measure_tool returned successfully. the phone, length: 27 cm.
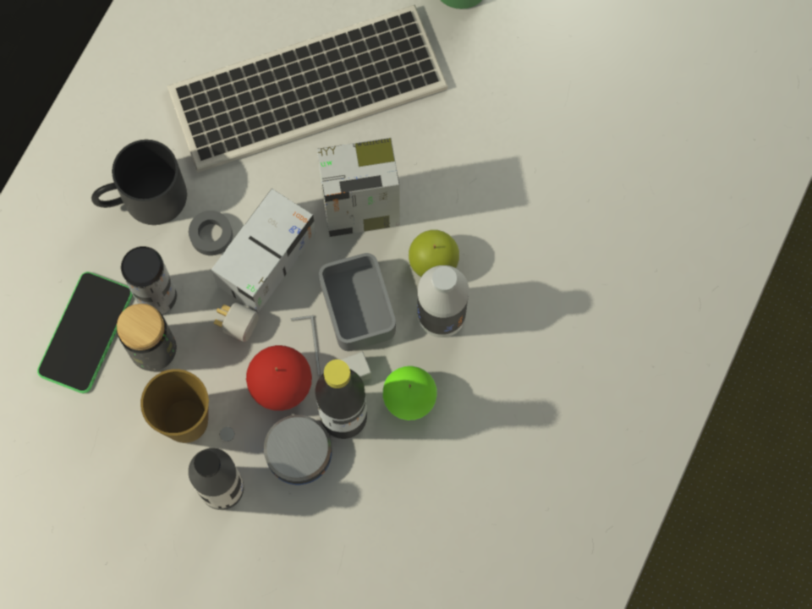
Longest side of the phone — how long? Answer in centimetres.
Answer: 27 cm
